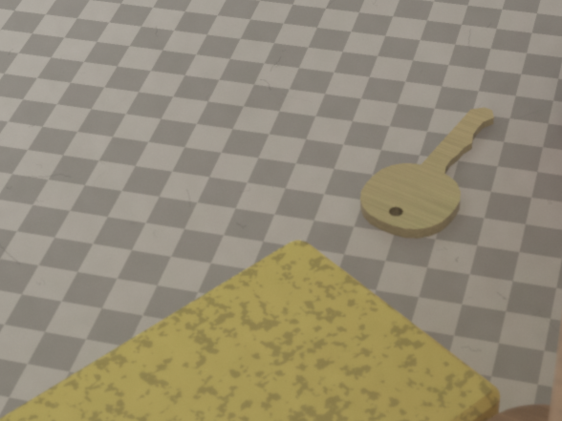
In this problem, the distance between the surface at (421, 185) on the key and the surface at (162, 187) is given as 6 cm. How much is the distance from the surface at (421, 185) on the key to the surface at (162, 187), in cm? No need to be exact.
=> I get 6 cm.
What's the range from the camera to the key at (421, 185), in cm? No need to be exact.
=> Depth: 32 cm.
